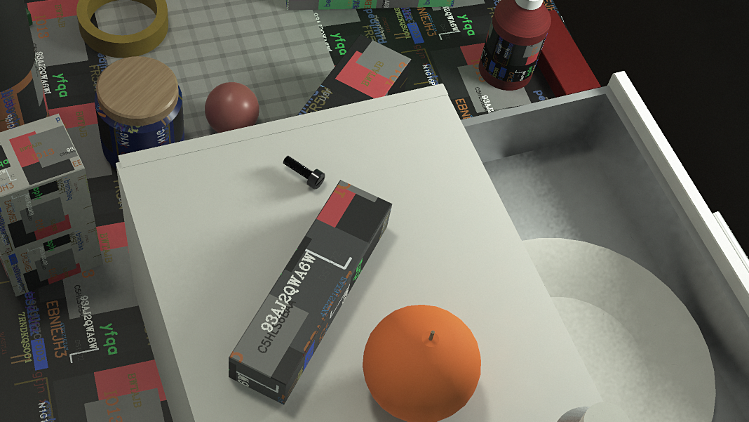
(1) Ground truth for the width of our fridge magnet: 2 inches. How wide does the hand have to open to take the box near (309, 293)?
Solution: 1.9 inches
